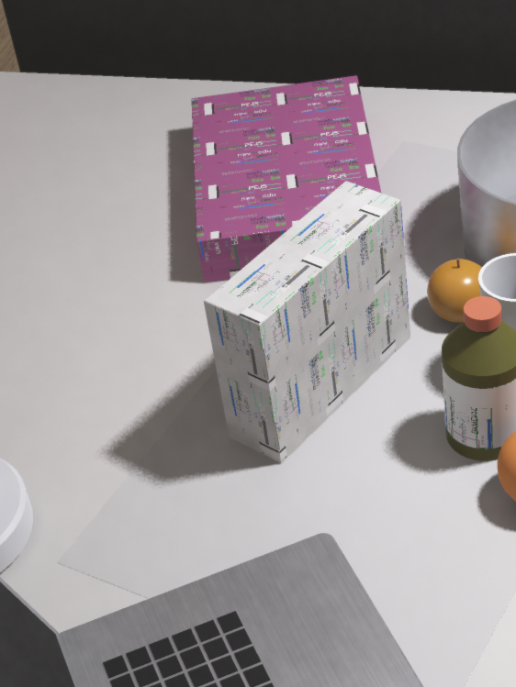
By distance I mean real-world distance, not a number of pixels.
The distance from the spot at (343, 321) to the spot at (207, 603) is 28.2 cm.
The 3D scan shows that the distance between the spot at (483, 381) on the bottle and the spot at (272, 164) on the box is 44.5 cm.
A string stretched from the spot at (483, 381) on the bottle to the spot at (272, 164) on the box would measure 44.5 cm.
